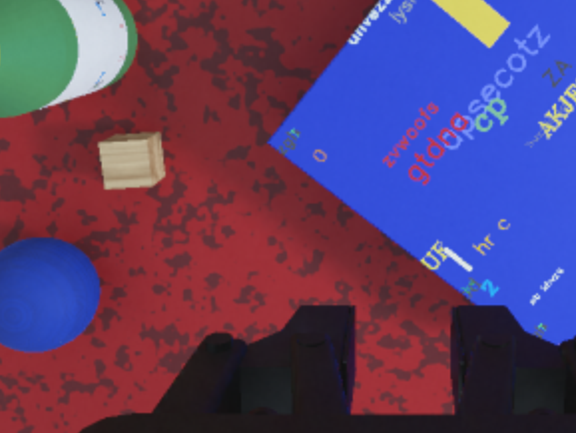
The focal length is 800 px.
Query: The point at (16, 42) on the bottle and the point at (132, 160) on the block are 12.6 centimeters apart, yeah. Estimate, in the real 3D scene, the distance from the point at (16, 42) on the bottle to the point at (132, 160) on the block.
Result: 12.6 centimeters
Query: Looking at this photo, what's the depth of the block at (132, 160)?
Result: 48.8 centimeters
